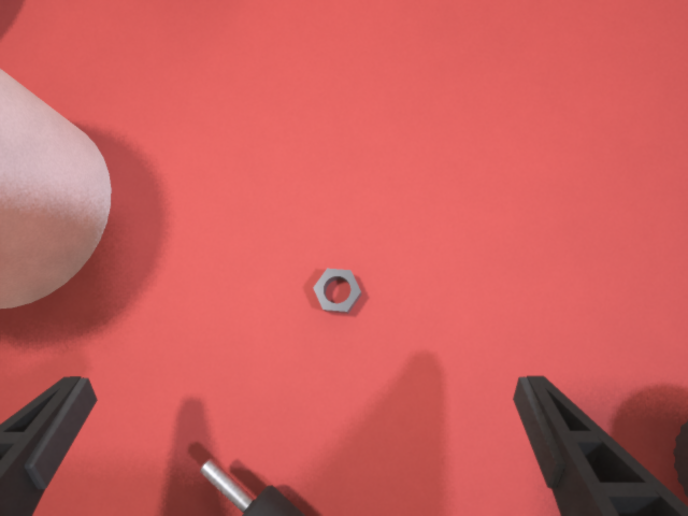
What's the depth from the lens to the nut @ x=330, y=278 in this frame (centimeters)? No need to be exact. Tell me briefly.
Close to 14 centimetres.
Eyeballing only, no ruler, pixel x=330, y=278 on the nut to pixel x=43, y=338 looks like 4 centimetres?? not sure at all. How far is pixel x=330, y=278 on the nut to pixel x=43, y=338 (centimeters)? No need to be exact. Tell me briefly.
Approximately 10 centimetres.
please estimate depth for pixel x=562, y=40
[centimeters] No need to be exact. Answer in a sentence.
I'd estimate 16 centimetres.
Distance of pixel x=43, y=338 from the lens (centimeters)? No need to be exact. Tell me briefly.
Depth: 15 centimetres.
